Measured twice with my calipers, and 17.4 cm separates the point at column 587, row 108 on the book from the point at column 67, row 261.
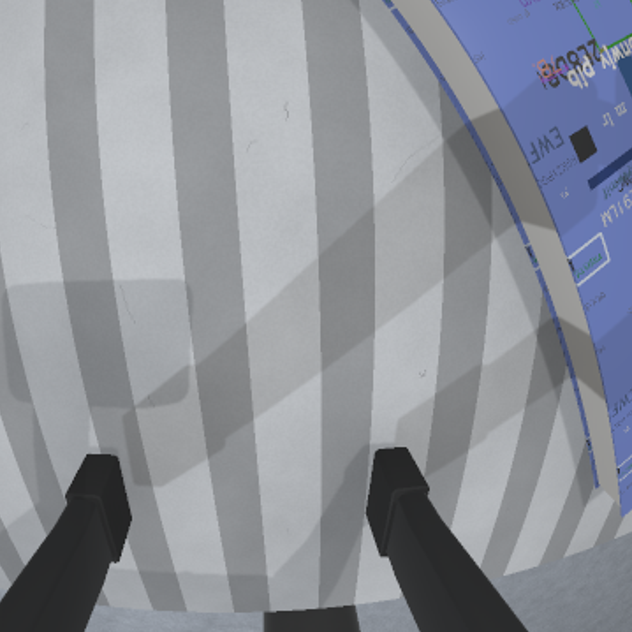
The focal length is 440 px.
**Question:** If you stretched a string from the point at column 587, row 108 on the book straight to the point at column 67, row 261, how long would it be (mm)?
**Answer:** 174

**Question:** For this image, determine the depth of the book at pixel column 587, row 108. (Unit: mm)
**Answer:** 107

